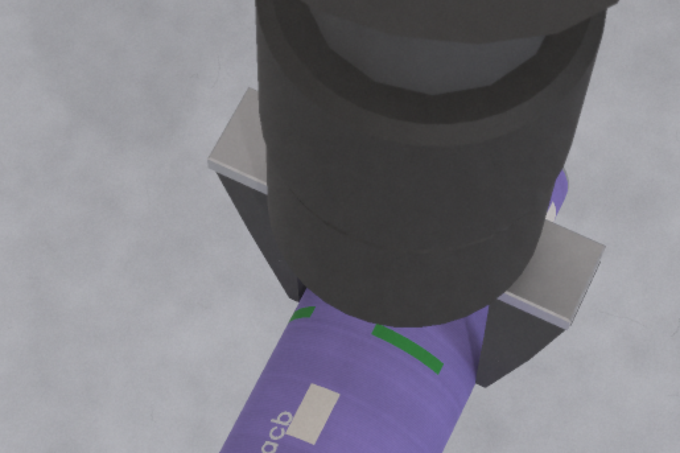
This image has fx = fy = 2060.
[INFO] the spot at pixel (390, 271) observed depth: 437 mm
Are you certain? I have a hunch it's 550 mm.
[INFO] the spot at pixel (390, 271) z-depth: 437 mm
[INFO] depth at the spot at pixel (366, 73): 378 mm
